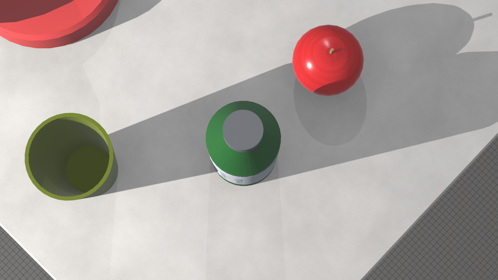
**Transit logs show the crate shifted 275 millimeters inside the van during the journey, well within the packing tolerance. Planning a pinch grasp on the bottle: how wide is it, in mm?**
around 58 millimeters

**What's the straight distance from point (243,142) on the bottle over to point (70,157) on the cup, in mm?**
around 199 millimeters

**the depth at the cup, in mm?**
around 765 millimeters

